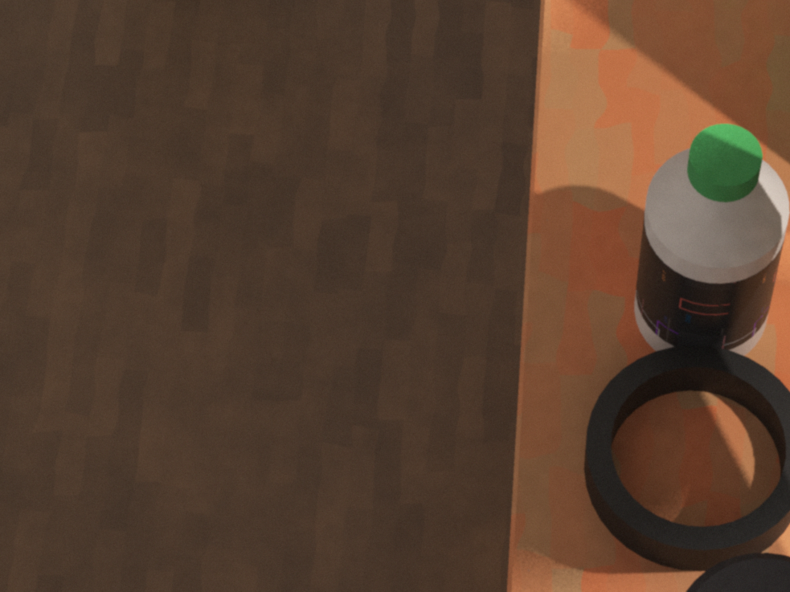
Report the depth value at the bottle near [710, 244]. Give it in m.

The depth is 1.044 meters.

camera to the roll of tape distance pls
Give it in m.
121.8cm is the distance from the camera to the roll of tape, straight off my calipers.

It's 1.218 meters.

